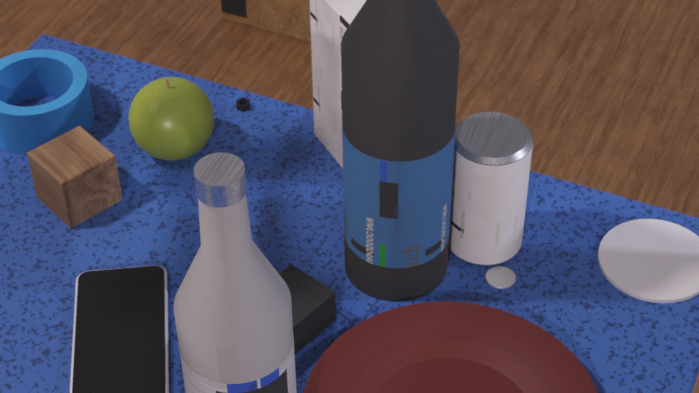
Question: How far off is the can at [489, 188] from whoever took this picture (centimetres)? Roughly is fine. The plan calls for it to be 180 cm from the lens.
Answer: about 109 cm

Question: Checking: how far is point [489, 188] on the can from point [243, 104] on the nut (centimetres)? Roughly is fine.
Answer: about 33 cm

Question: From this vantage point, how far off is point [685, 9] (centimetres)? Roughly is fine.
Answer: about 284 cm

